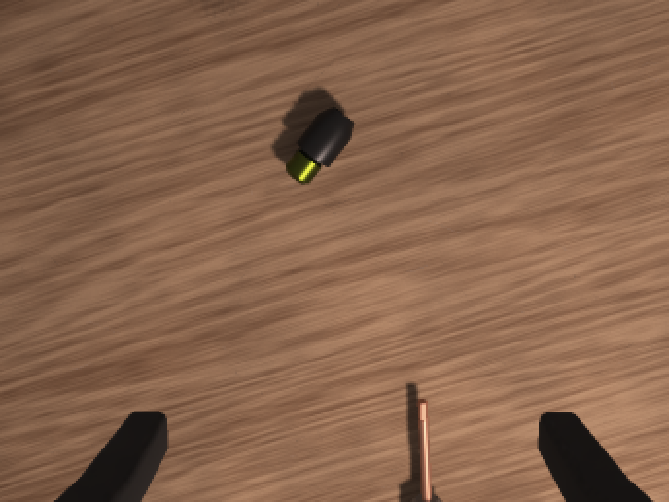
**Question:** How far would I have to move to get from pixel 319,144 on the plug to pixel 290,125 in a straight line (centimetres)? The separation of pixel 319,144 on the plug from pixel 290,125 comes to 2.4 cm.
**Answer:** 2.4 cm.

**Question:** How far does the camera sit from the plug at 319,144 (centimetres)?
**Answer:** 29.1 cm.

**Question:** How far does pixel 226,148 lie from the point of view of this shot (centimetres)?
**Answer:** 31 cm.

